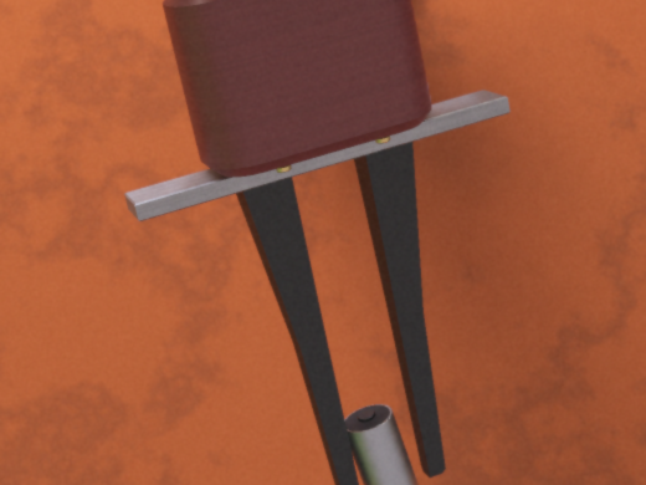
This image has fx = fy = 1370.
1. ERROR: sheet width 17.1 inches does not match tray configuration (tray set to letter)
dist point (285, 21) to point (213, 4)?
About 0.9 inches apart.
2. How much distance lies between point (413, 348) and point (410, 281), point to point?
My estimate is 1 inch.
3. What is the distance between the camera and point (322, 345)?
Roughly 18.1 inches from the viewpoint.
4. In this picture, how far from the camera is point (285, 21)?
The camera is 16.3 inches from point (285, 21).
